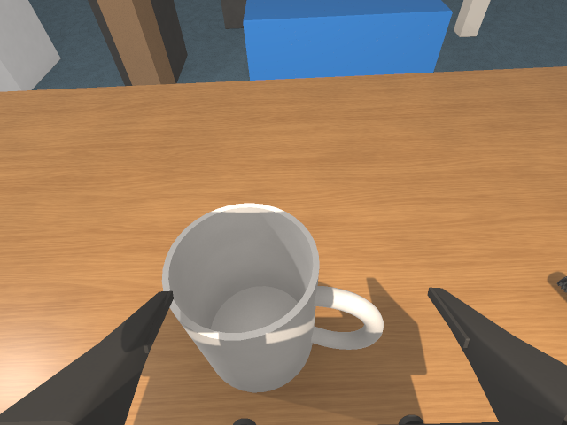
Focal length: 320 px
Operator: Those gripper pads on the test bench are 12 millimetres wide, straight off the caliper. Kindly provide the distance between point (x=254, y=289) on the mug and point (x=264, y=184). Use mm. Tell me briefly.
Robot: The Euclidean distance from point (x=254, y=289) on the mug to point (x=264, y=184) measures 116 millimetres.
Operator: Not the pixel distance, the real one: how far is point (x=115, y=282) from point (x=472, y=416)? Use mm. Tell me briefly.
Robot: The direct distance between point (x=115, y=282) and point (x=472, y=416) works out to 262 millimetres.
